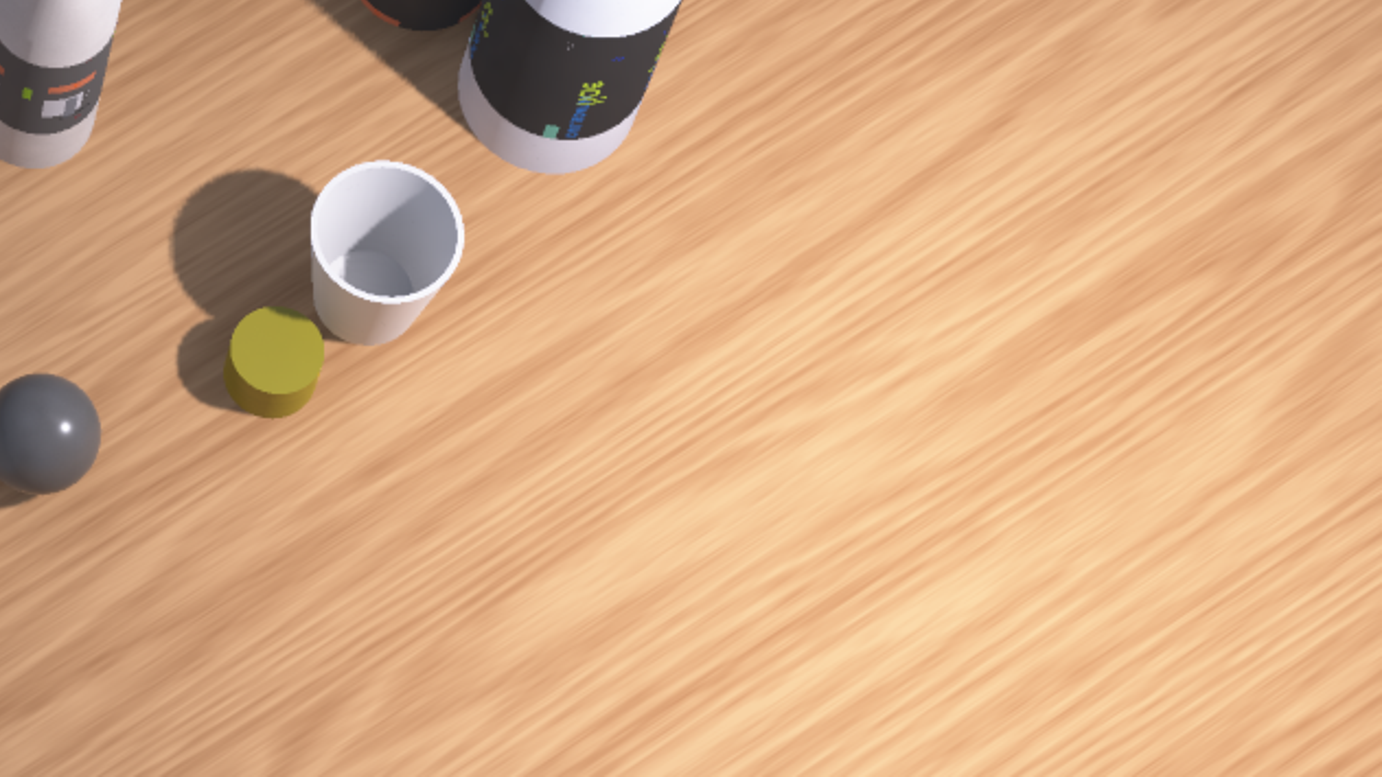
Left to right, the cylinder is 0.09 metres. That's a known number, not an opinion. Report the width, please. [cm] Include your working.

Real size ≈ 9.0 cm (your figure)
Answer: 9.0 cm
